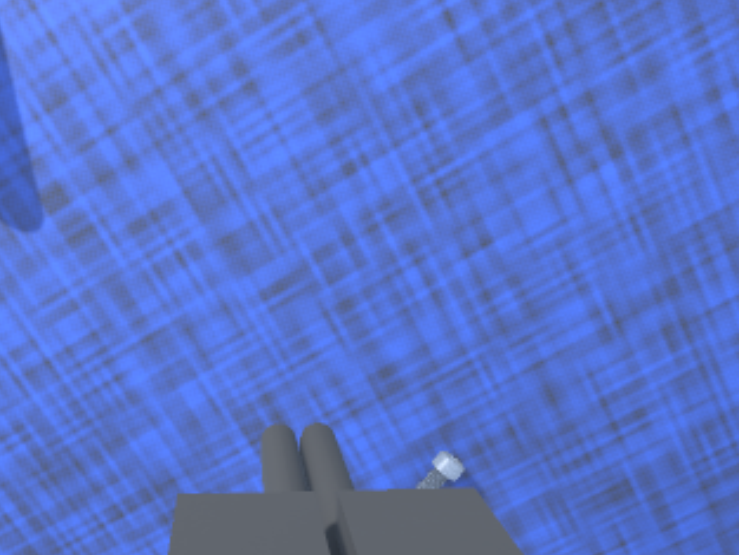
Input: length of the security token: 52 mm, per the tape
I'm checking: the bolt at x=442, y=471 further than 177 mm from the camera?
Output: Yes
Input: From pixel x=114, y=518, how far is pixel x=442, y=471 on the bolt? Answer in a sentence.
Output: My estimate is 108 mm.
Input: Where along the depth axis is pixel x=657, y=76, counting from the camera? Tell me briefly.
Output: 240 mm, roughly.
